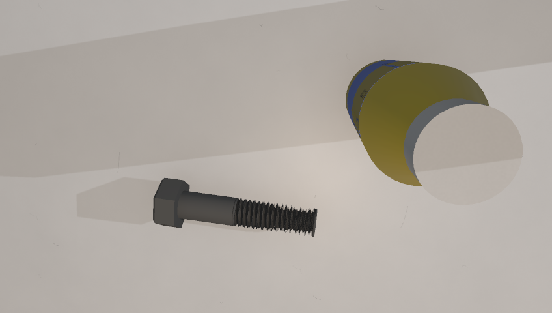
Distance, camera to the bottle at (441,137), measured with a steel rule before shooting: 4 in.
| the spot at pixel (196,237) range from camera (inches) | 11 |
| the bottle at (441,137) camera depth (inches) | 4 |
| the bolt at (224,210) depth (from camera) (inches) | 9 |
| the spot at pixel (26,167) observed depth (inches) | 11 |
